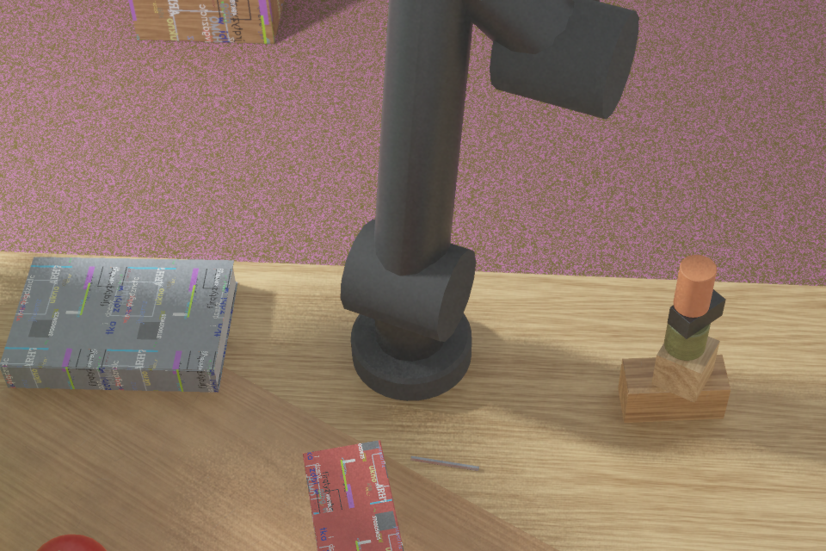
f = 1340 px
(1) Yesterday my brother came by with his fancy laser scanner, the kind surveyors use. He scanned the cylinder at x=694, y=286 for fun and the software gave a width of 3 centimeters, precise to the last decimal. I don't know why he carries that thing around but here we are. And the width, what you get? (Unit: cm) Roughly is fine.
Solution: 3 centimeters
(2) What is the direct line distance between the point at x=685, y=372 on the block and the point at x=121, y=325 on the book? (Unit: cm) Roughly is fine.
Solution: 54 centimeters
